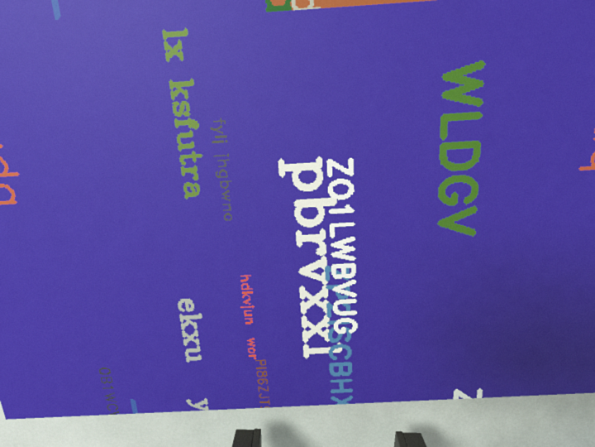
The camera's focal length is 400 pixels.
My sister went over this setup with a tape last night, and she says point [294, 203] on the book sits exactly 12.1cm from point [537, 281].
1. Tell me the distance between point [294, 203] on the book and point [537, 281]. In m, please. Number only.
0.121
